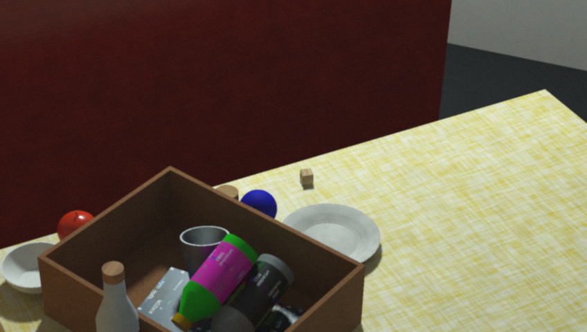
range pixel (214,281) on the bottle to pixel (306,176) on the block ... 0.45 m
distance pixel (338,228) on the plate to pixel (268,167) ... 0.66 m
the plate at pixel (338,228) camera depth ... 2.17 m
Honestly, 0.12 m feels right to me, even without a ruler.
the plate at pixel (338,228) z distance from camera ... 2.17 m
